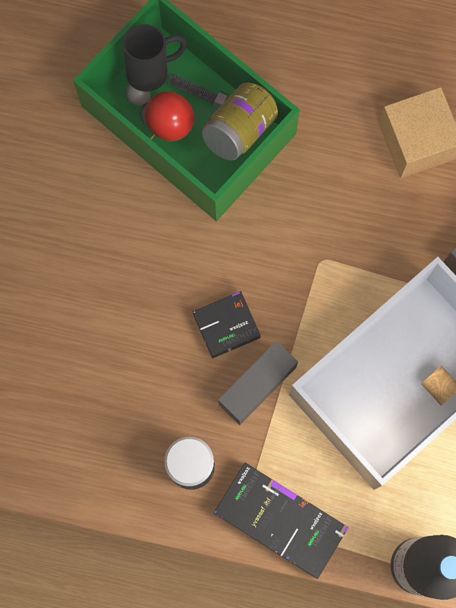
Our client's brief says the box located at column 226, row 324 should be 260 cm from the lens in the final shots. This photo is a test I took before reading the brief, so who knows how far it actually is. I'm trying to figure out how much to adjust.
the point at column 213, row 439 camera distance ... 204 cm
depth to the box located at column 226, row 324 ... 205 cm
